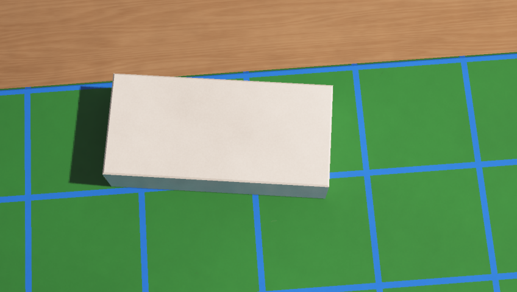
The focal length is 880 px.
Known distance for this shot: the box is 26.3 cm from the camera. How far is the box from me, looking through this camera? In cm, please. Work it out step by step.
Distance ≈ 26.3 cm (as stated)
There's nothing to calculate: the depth is 26.3 cm.
